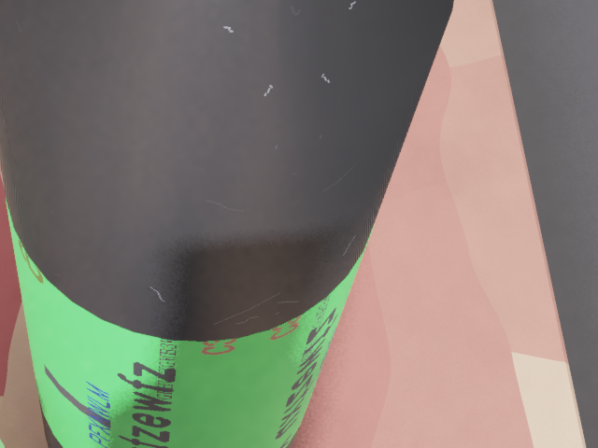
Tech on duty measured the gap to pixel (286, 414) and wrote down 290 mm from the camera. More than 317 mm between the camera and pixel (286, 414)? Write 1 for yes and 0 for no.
0

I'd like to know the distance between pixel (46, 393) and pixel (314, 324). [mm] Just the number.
87

